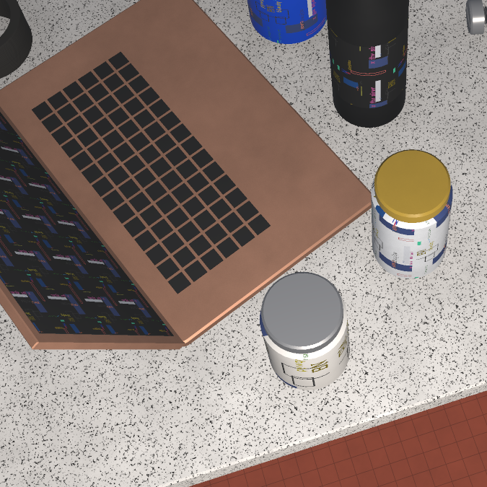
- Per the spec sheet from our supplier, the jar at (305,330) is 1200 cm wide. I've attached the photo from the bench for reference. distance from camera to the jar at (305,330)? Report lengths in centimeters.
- 94.4 cm
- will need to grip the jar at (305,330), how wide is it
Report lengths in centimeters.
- Roughly 7.2 cm. The 1200 cm figure must have the wrong number or unit.
